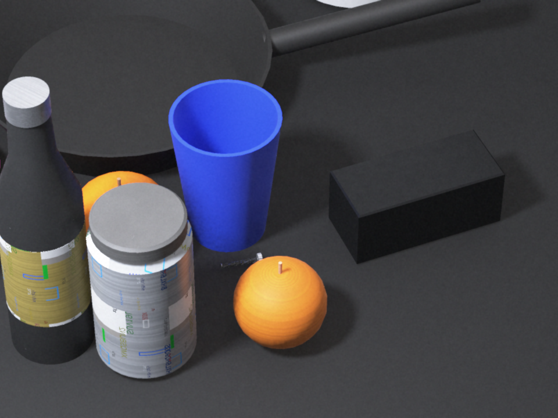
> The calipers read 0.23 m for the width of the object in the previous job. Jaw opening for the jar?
approx. 0.07 m
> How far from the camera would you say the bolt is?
approx. 1.53 m
